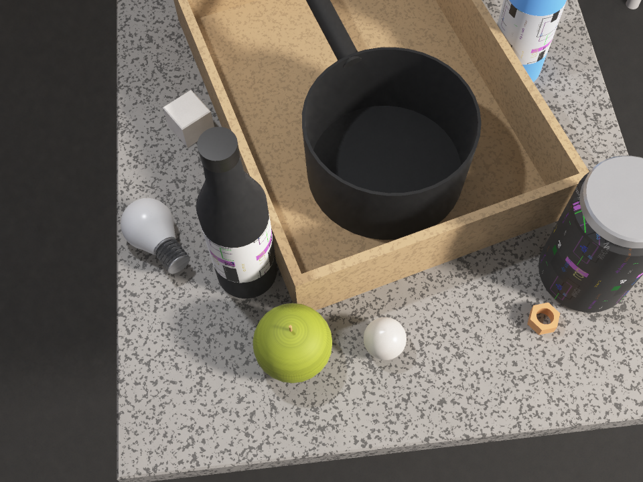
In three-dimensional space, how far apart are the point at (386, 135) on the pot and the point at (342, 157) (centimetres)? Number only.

5.4

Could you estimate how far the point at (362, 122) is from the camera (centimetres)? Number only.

87.4

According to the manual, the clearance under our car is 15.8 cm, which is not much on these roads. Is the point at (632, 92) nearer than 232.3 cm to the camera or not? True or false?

True

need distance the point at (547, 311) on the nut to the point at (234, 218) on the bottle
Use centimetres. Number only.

32.2

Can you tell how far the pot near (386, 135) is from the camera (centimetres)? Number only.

86.6

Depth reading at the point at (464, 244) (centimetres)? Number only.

78.4

